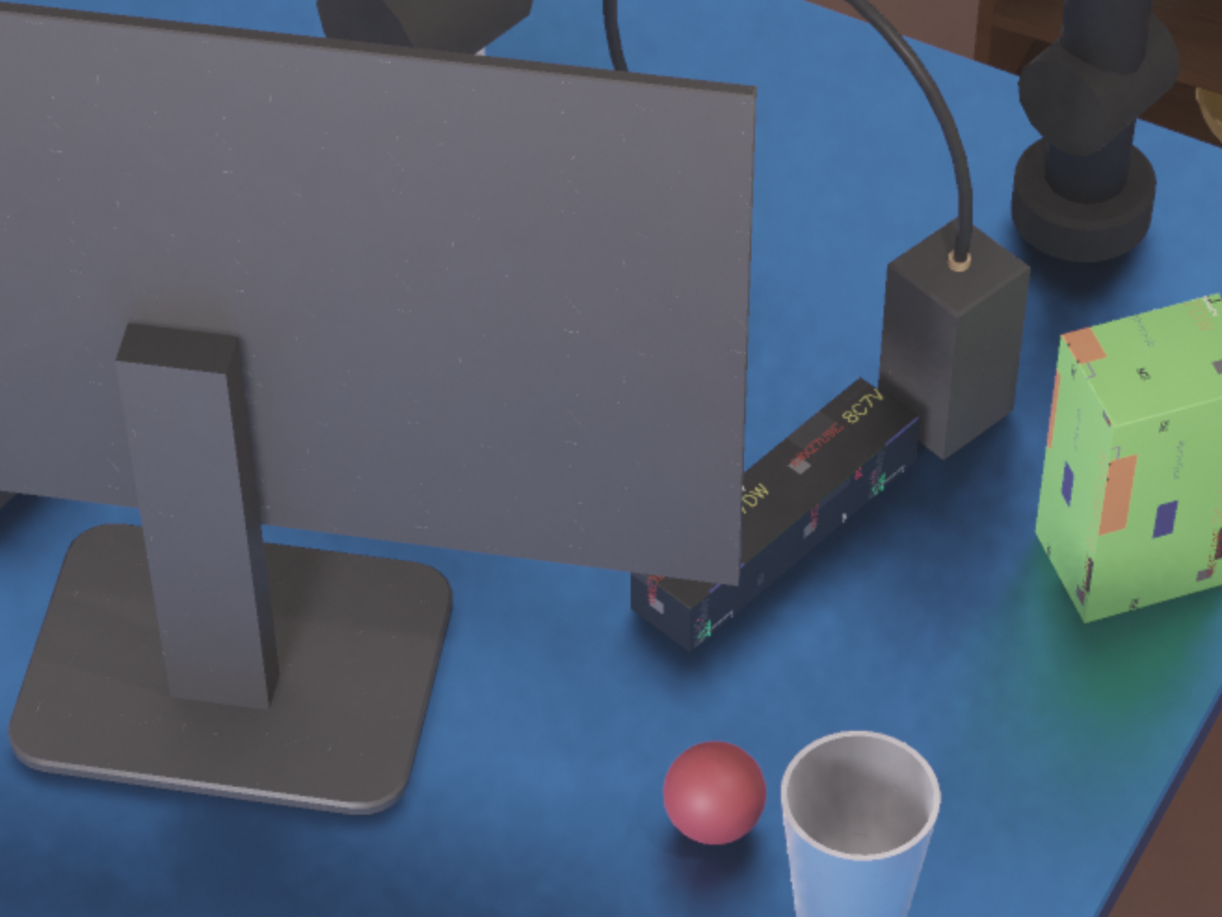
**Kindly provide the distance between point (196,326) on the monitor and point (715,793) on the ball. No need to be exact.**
36 cm

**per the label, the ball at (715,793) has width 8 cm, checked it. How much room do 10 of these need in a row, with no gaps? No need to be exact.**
80 cm

